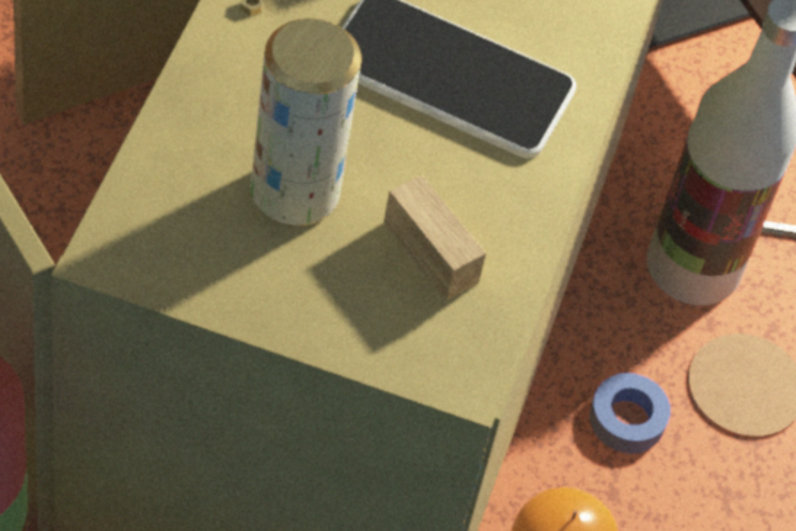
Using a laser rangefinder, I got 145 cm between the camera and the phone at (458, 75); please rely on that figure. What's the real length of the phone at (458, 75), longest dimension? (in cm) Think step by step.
Depth = 145.0 cm, as given
Endpoints: (345, 26), (558, 121)
Apparent size = √((558 - 345)² + (121 - 26)²) = 233 px
Focal length ≈ 2330 px
Actual size = depth × apparent size / focal length = 145.0 × 233 / 2330 = 14.5 cm
